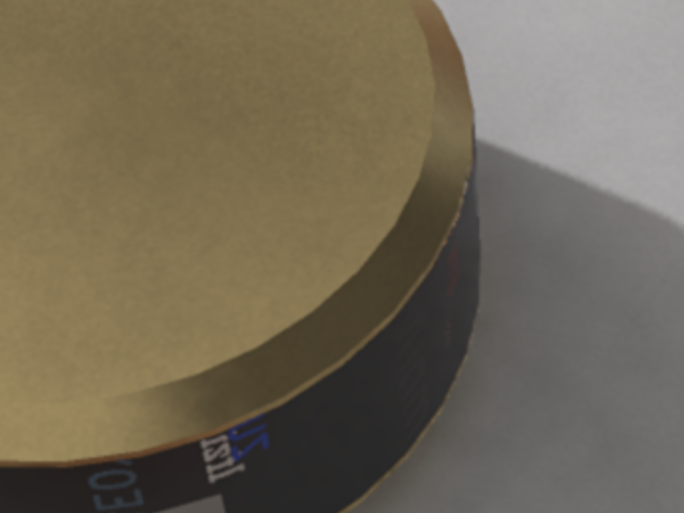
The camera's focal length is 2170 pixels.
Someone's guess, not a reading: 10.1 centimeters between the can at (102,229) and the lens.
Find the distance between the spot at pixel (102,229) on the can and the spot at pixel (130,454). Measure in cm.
2.5 centimeters

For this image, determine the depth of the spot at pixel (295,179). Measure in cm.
22.5 centimeters

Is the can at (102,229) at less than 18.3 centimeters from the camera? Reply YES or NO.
NO

